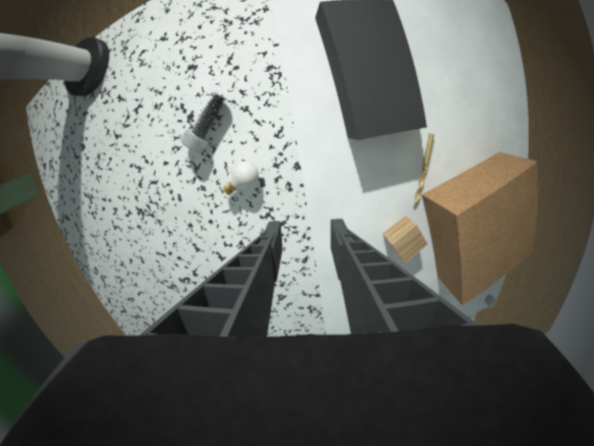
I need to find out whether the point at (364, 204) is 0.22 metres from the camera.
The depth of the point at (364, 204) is 0.297 metres.
